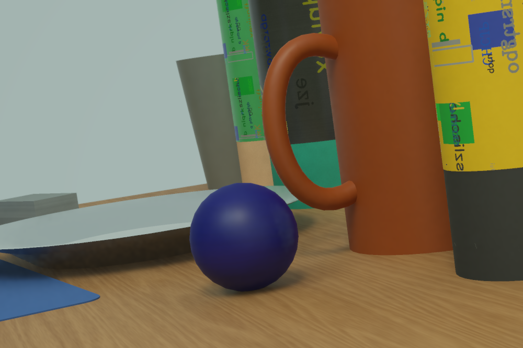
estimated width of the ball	42 millimetres
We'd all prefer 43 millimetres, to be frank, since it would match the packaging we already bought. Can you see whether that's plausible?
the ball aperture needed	42 millimetres
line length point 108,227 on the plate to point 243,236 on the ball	264 millimetres
